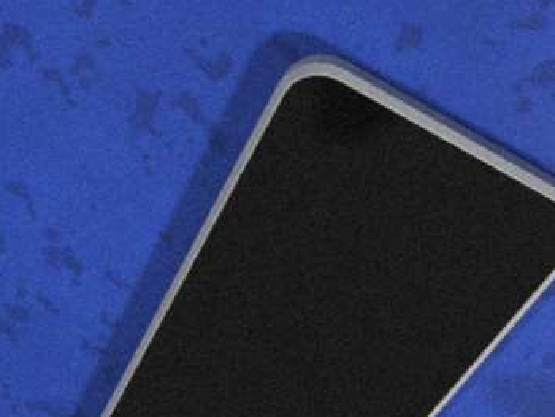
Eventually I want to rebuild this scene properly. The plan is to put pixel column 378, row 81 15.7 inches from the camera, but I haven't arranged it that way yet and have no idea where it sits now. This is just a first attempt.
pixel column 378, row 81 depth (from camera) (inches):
6.9
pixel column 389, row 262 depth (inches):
7.5
